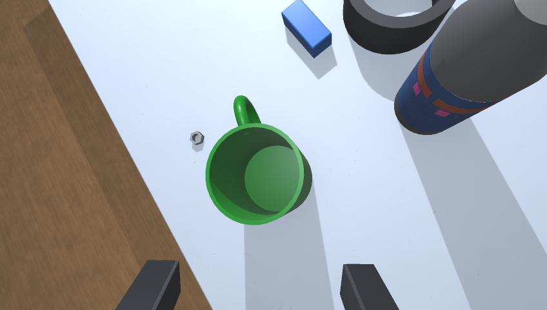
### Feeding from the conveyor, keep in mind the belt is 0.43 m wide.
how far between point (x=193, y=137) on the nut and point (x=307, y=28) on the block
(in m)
Roughly 0.163 m

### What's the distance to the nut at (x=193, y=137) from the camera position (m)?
Roughly 0.314 m

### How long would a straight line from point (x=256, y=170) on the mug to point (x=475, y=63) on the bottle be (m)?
Roughly 0.201 m

